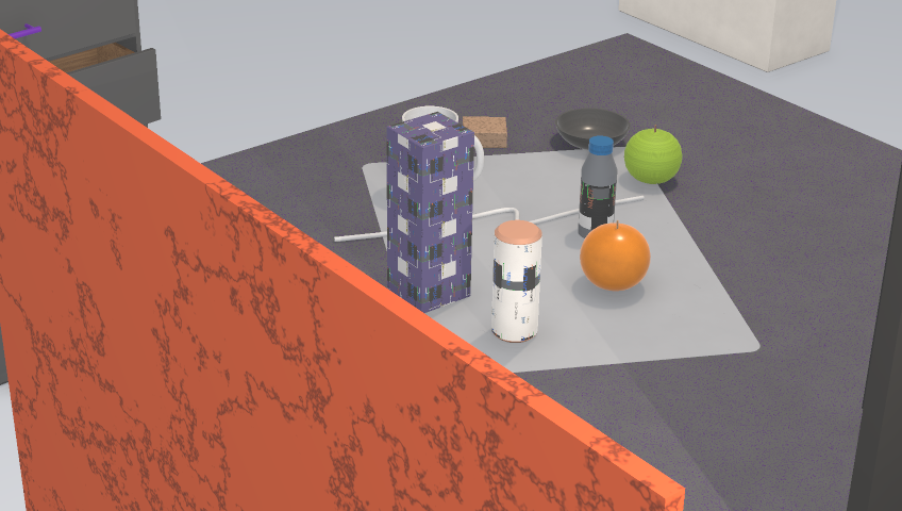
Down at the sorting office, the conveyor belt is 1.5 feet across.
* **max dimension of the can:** 0.5 feet
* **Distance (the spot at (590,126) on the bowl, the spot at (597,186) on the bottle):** 1.1 feet
